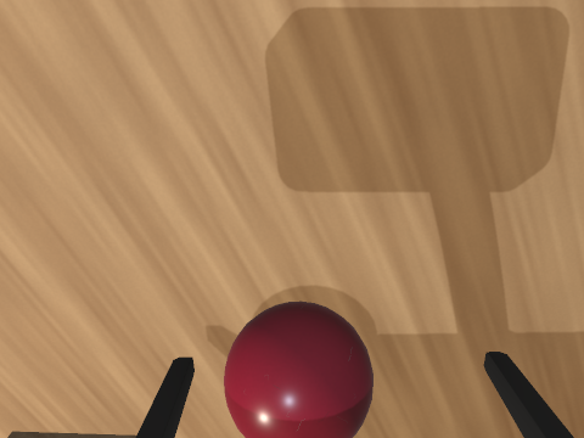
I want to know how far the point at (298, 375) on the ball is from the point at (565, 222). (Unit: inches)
3.4 in
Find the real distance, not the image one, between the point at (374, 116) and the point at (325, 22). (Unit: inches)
1 in
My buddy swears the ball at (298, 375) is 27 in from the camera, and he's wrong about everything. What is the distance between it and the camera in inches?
3.6 in
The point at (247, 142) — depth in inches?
4.2 in
